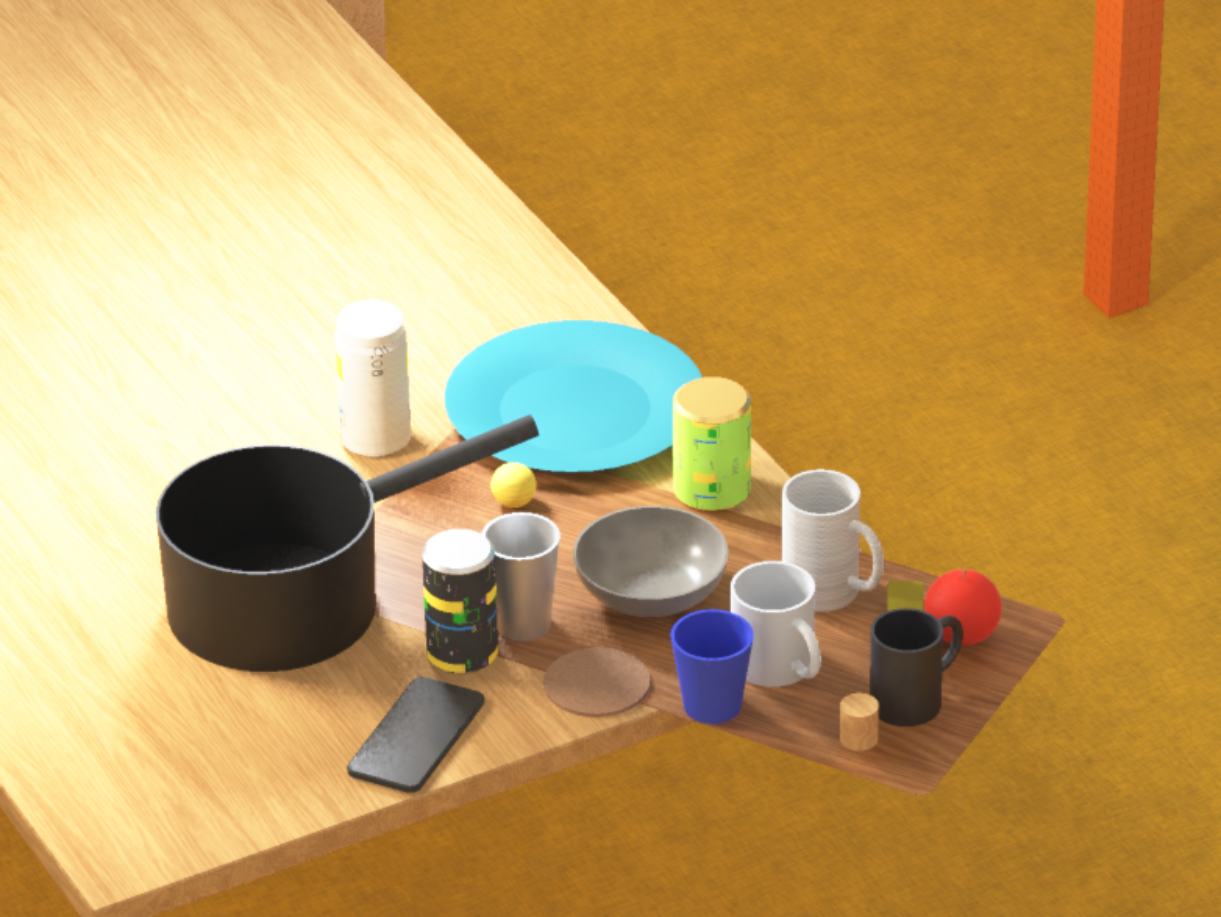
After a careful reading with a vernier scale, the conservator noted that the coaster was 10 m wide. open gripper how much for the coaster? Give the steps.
10 m can't be right, so I'll go by the picture.
Depth ~ 507.5 cm
Endpoints: (544, 682), (648, 682)
Size in the image = 648 - 544 = 104 px
Focal length ~ 5560 px
Real size = depth * size in the image / focal length = 507.5 * 104 / 5560 = 9.5 cm
